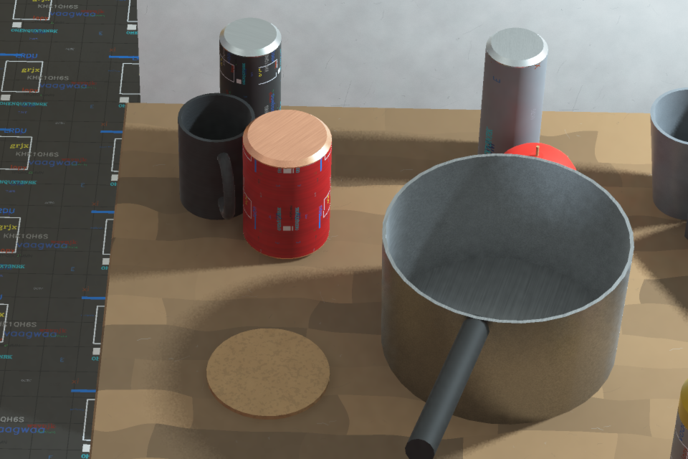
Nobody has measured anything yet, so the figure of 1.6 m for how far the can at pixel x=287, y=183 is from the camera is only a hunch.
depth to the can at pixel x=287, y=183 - 2.13 m
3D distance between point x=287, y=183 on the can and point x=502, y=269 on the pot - 0.2 m
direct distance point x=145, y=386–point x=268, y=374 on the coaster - 0.1 m
